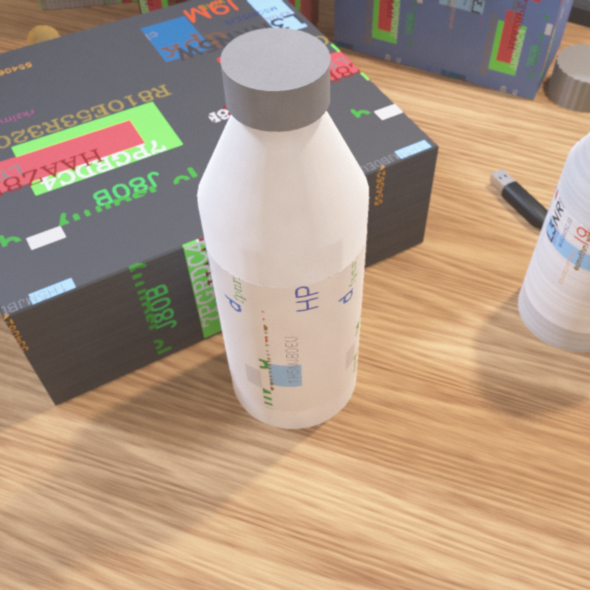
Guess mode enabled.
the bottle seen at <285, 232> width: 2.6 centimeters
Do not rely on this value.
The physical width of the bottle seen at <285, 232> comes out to 5.2 centimeters.
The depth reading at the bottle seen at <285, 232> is 21.3 centimeters.
